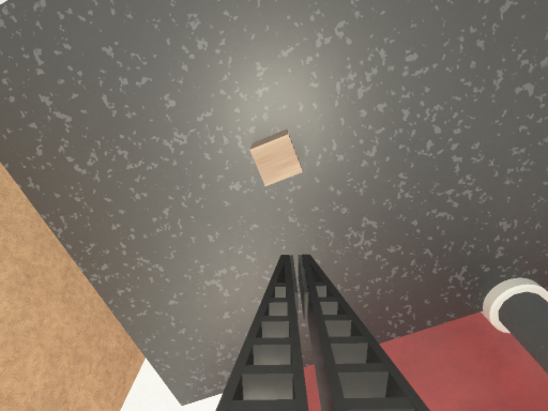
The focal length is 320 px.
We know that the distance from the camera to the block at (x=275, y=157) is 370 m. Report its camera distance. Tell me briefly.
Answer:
That 370 m doesn't fit this picture. I'd estimate 373 mm.
